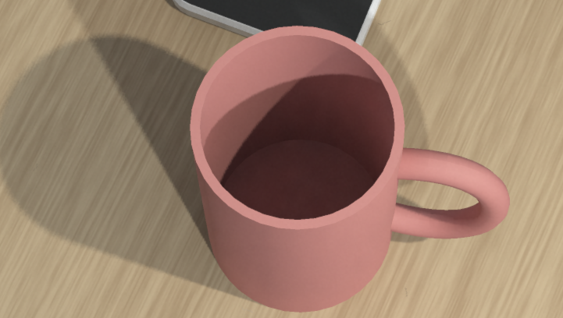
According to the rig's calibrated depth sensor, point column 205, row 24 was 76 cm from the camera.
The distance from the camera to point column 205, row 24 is 76 cm.
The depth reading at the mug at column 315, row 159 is 74 cm.
